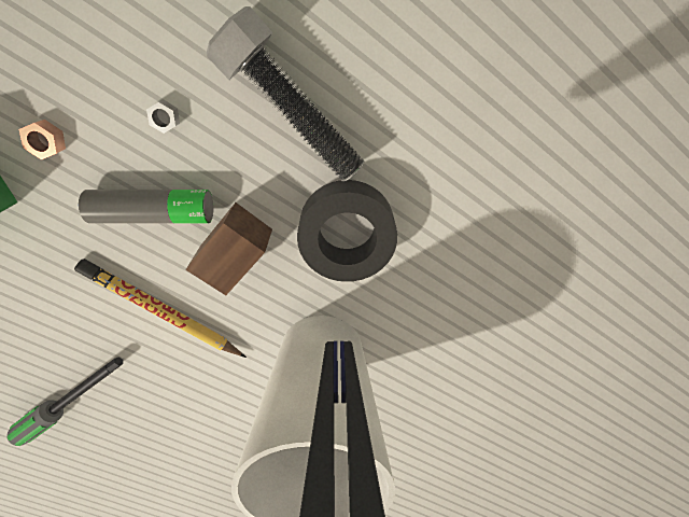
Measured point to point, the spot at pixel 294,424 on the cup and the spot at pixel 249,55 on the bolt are 164 mm apart.
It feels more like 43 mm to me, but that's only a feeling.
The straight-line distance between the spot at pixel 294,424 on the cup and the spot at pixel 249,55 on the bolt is 164 mm.
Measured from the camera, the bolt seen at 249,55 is 174 mm away.
